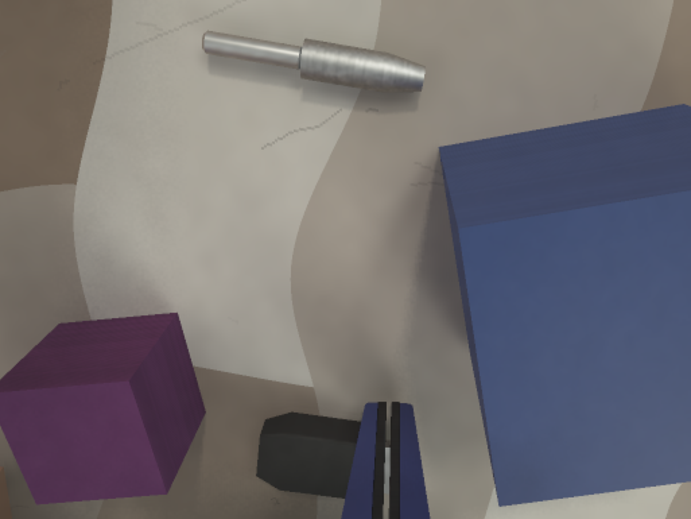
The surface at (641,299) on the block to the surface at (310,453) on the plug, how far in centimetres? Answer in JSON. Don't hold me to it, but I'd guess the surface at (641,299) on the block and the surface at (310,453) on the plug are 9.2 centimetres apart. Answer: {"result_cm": 8.9}
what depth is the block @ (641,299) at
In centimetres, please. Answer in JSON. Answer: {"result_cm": 8.1}
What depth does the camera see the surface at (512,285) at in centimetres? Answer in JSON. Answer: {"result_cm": 8.1}
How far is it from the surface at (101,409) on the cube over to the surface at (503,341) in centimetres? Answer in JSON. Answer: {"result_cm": 7.8}
